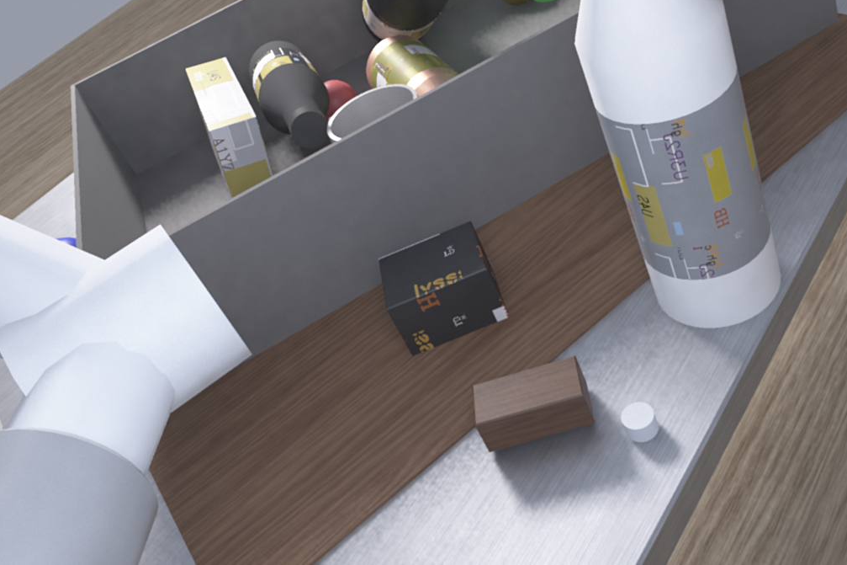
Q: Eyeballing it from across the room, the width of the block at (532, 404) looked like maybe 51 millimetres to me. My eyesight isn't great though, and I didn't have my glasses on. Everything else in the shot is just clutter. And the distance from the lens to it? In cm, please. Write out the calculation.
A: True size ~ 3.8 cm
Edges: (522, 371), (540, 438)
Size in the image = sqrt((540 - 522)**2 + (438 - 371)**2) = 69 px
Focal length ~ 900 px
Distance = focal length * true size / size in the image = 900 * 3.8 / 69 = 49.6 cm
